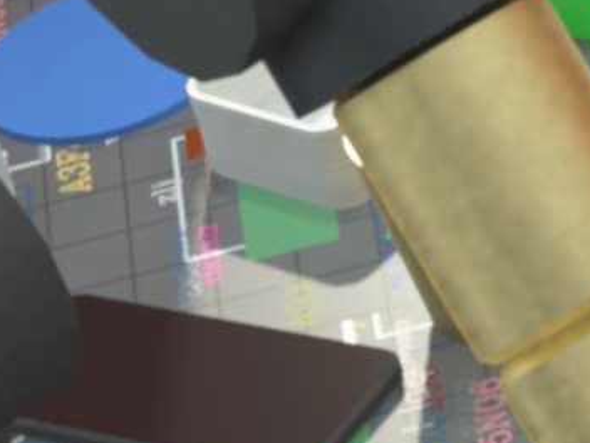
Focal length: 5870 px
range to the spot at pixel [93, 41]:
7.3 feet
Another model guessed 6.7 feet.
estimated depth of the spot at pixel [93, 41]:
7.3 feet
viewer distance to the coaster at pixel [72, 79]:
7.3 feet
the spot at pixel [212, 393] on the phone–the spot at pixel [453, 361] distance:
0.3 feet
